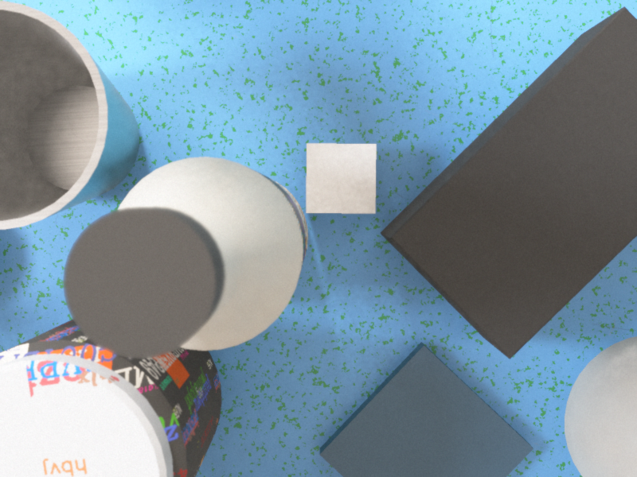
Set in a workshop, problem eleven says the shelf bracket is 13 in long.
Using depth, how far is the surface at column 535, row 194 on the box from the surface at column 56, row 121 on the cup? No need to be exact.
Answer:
roughly 9 in
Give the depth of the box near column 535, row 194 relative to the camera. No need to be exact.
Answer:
roughly 13 in
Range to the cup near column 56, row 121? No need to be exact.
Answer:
roughly 15 in
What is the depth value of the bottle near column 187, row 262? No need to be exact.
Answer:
roughly 6 in
